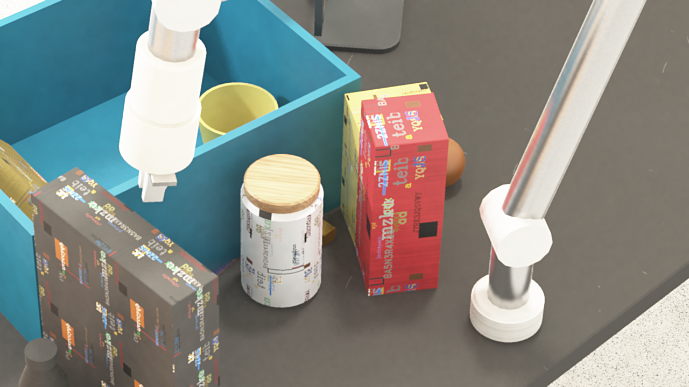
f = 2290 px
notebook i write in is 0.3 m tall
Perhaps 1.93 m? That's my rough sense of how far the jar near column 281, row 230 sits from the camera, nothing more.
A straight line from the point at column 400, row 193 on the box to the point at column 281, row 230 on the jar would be 0.12 m long.
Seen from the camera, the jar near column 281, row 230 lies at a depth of 2.27 m.
